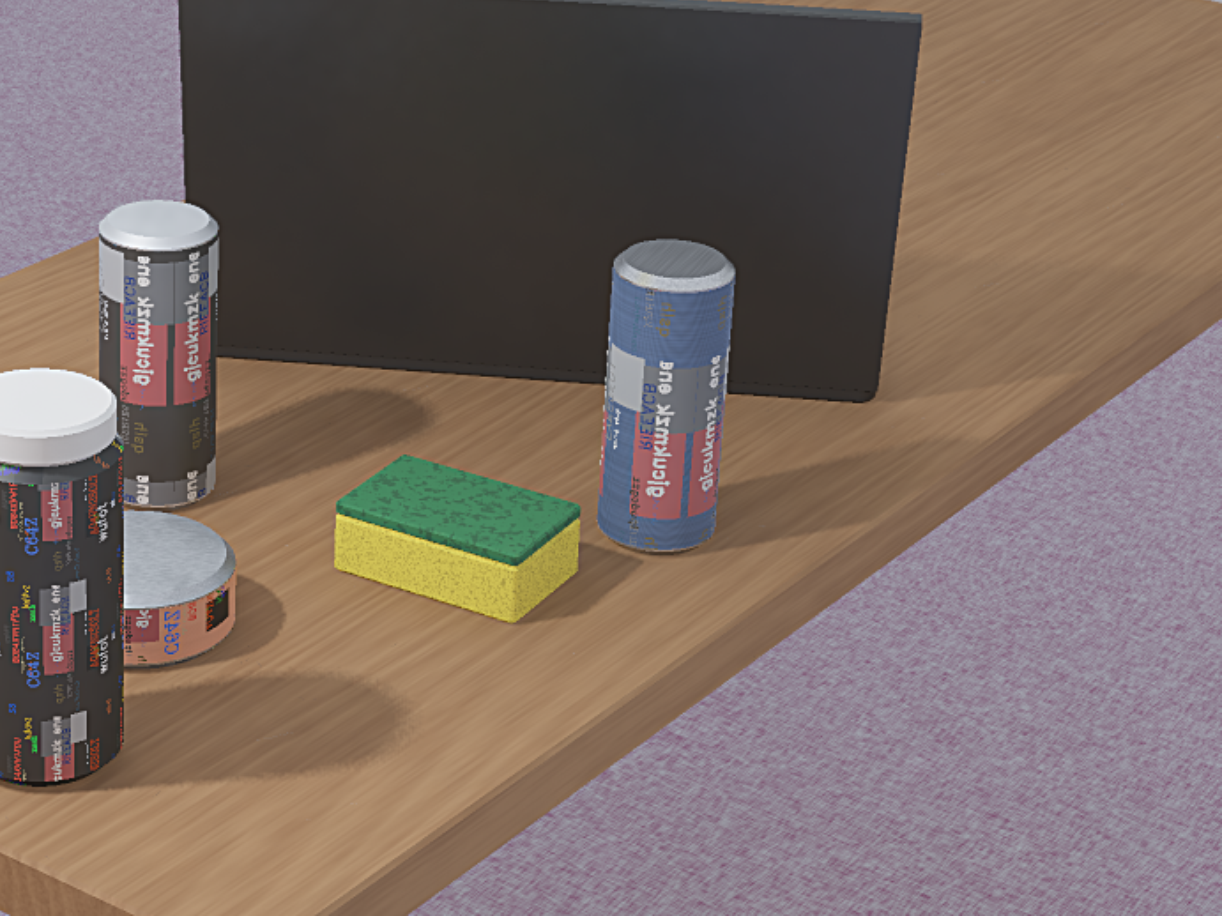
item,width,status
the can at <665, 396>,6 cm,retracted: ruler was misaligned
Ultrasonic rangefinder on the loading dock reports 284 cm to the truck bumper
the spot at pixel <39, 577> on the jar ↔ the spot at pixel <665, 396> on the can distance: 33 cm
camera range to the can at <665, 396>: 144 cm
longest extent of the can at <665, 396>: 14 cm
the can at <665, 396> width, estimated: 5 cm
